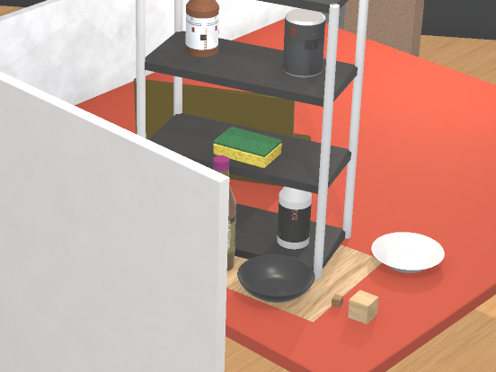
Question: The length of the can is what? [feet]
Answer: 0.4

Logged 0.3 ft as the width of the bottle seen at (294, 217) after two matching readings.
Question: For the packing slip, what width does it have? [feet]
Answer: 0.3

